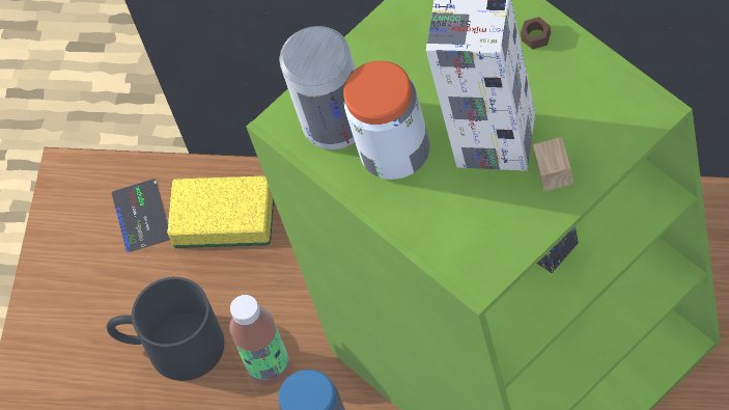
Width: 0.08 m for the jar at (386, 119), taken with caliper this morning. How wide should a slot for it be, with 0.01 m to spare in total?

0.09 m

